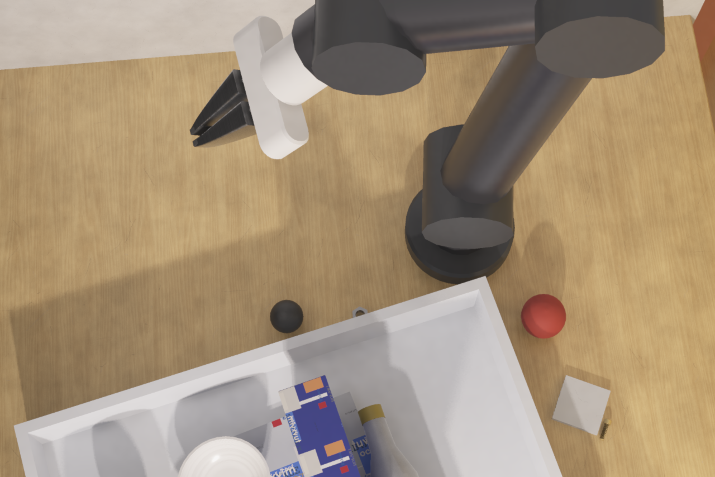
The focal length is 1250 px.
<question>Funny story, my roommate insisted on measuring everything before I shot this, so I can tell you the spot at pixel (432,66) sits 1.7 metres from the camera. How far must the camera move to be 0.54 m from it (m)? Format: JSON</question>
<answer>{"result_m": 1.16}</answer>
